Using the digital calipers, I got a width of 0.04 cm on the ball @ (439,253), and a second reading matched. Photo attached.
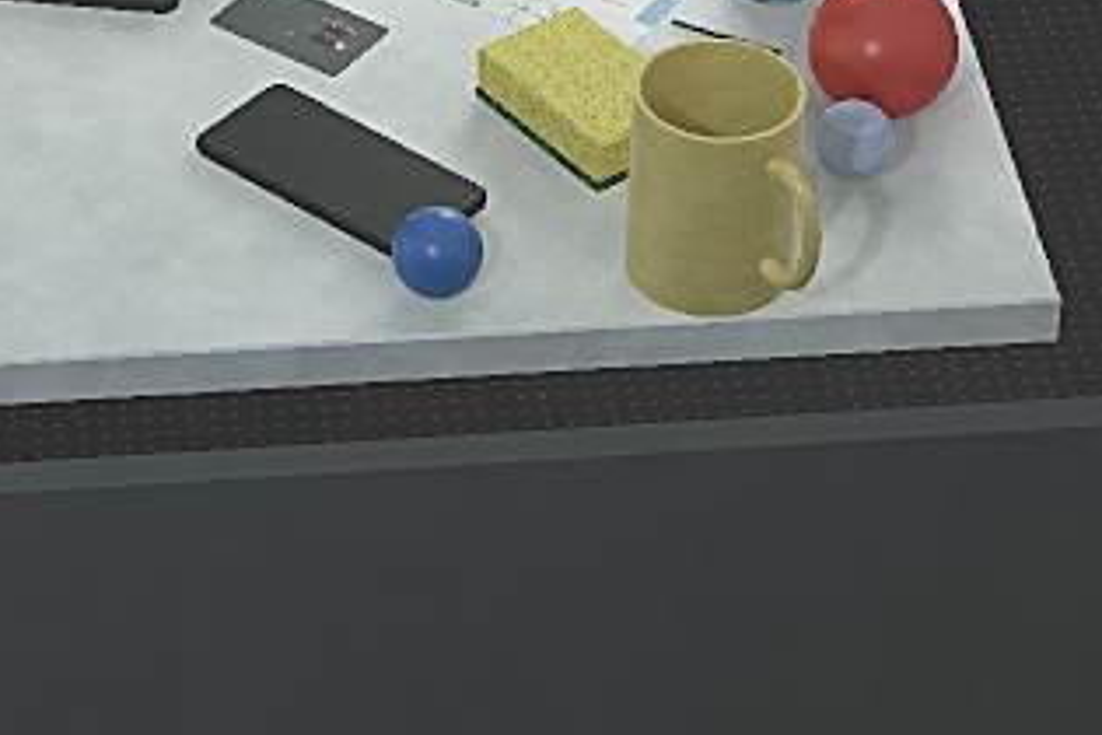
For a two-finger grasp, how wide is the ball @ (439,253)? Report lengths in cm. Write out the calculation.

0.04 cm can't be right, so I'll go by the picture.
Depth ≈ 272.9 cm
Opposite edges: (393, 253), (481, 253)
Size in the image = 481 - 393 = 88 px
Focal length ≈ 5350 px
Actual size = depth · size in the image / focal length = 272.9 · 88 / 5350 = 4.5 cm
